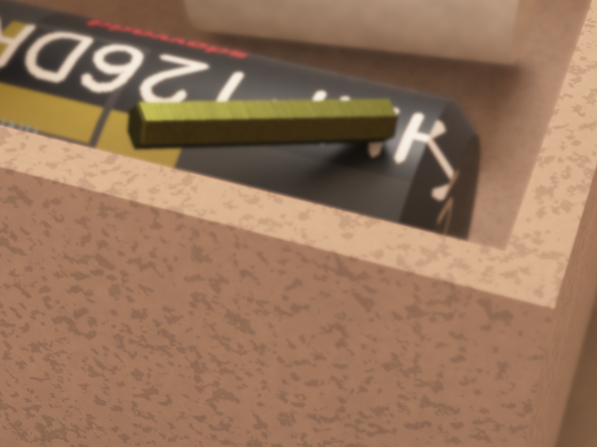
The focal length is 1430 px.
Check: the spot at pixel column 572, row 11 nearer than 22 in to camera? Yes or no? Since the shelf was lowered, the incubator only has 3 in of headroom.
Yes.

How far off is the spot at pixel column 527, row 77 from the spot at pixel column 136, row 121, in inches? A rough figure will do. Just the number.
8

